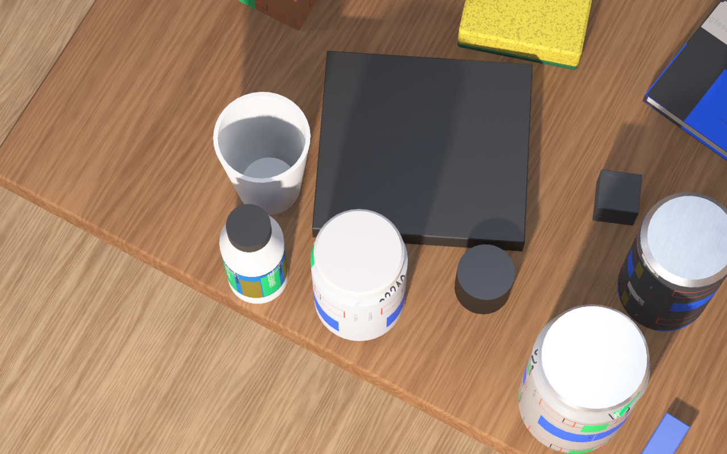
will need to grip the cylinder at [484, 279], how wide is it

Around 4 cm

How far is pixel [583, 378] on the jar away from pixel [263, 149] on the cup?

Around 31.2 cm

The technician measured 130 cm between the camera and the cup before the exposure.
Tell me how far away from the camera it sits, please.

130 cm

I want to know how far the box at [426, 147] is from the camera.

Around 129.6 cm

